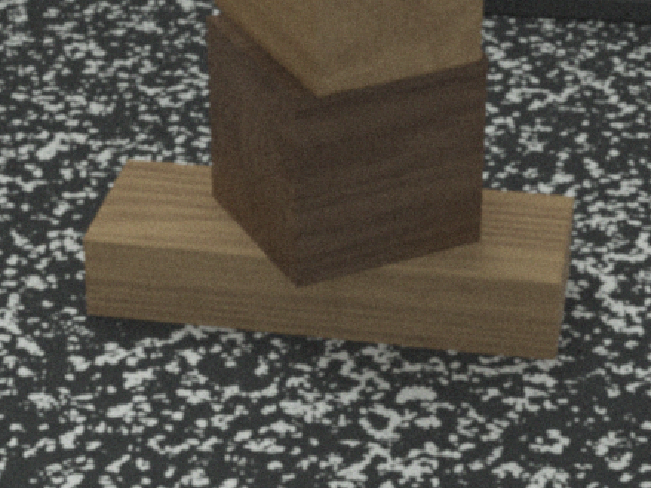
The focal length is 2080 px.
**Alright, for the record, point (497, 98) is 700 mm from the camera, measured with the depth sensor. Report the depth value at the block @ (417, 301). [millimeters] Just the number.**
561

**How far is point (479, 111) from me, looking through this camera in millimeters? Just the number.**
547

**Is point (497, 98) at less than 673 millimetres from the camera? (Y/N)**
N

